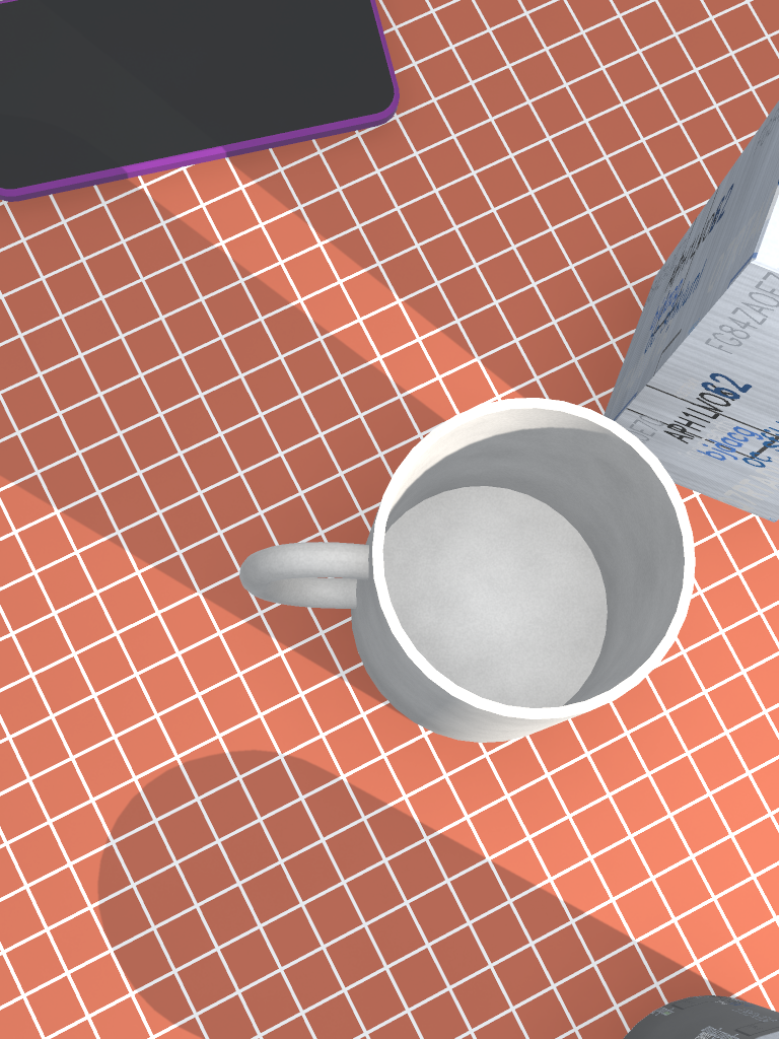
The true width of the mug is 8.5 cm.
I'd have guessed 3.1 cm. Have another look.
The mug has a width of 8.5 cm.
